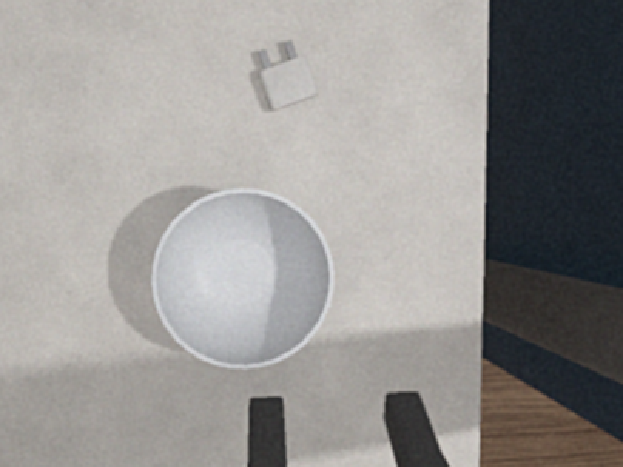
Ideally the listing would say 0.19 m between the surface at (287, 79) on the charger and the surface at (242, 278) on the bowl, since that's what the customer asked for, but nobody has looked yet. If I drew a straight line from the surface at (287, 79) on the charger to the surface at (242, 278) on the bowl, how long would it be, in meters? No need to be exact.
0.16

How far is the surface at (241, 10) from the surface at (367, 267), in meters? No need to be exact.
0.23

